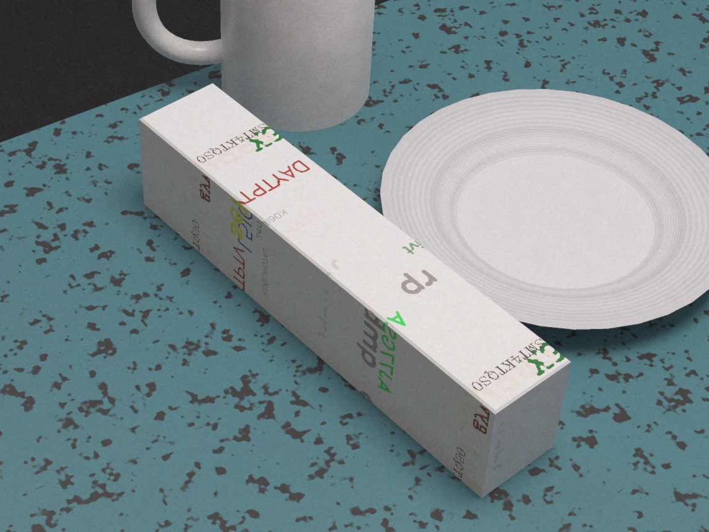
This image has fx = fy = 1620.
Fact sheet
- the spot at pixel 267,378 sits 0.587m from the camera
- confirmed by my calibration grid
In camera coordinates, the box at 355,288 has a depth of 0.558m.
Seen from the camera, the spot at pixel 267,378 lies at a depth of 0.587m.
